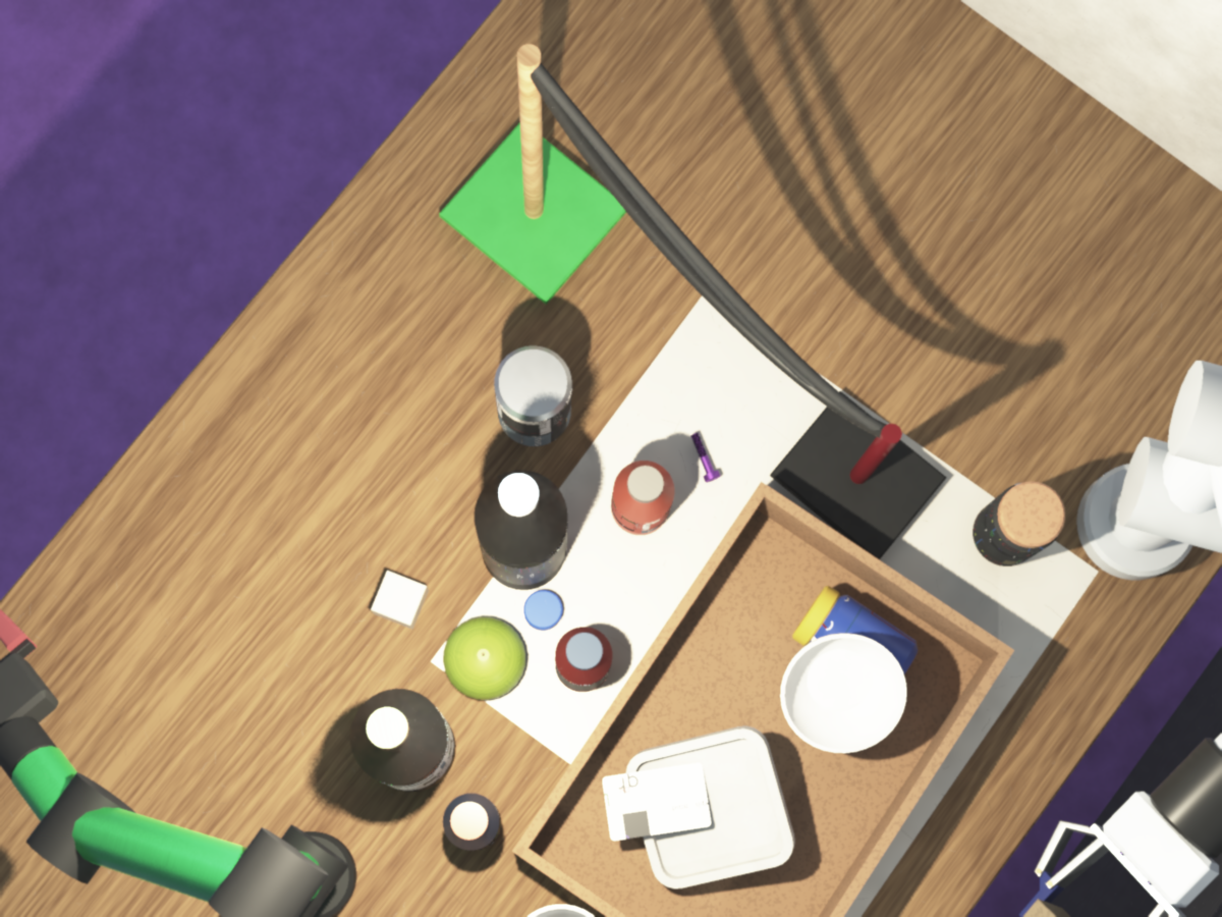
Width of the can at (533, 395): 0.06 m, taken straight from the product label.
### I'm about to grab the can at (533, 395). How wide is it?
0.06 m

